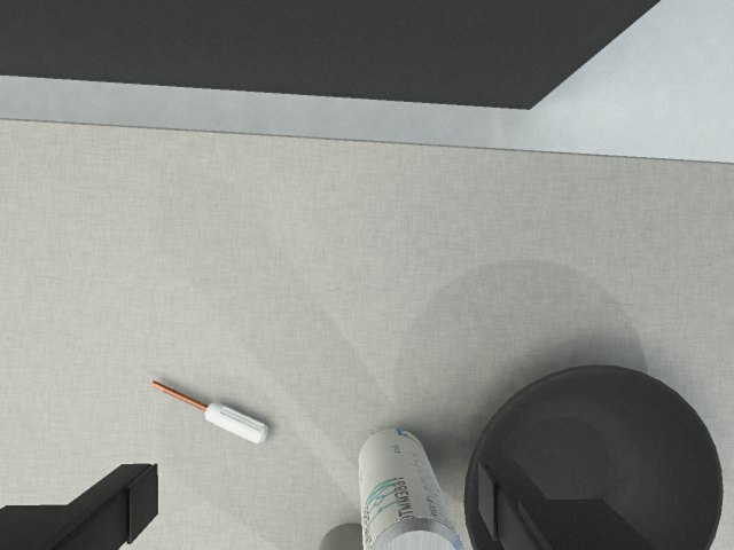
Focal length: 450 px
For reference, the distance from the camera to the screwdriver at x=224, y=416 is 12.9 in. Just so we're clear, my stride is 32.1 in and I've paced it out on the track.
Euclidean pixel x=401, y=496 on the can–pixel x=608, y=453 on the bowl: 7.9 in
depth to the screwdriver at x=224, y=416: 12.9 in
